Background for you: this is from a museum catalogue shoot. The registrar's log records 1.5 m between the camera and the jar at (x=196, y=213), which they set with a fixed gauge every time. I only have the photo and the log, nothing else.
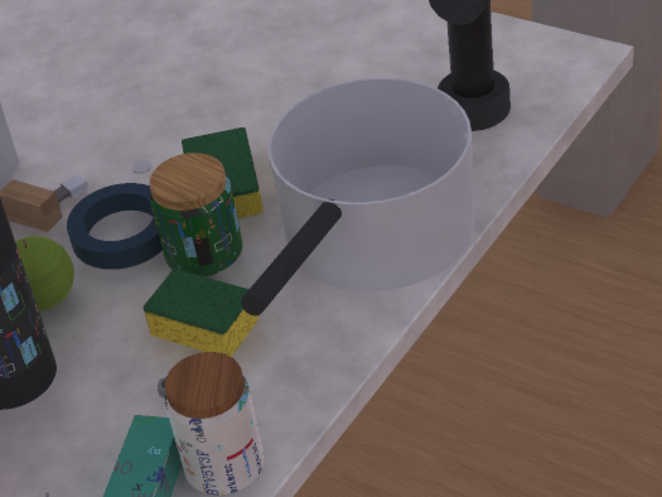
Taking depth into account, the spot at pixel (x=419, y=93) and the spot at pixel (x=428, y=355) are 1.23 m apart.
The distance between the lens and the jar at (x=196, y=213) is 1.5 m.
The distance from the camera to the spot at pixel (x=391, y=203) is 1.44 m.
